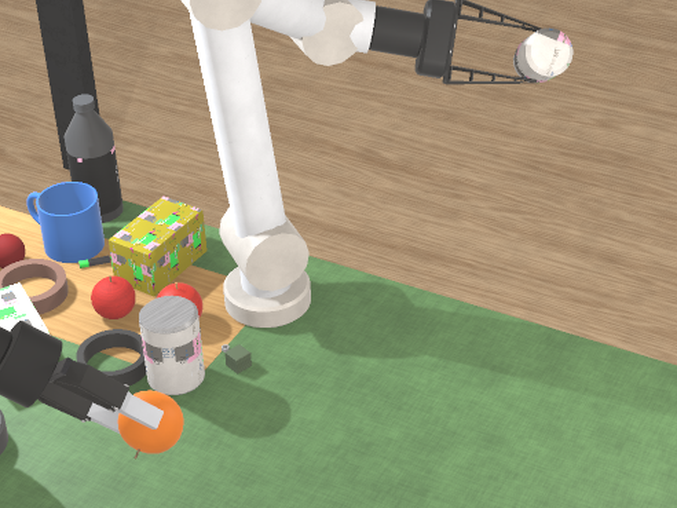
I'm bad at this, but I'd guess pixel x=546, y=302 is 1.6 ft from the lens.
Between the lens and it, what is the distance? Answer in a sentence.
Along the camera's viewing axis, pixel x=546, y=302 is 11.1 ft out.
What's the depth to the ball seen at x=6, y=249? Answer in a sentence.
In camera coordinates, the ball seen at x=6, y=249 has a depth of 6.9 ft.
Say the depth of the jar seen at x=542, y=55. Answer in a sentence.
In camera coordinates, the jar seen at x=542, y=55 has a depth of 6.4 ft.
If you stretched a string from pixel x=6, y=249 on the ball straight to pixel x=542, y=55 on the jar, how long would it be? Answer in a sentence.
In the real scene, pixel x=6, y=249 on the ball and pixel x=542, y=55 on the jar are separated by 2.6 ft, point to point.
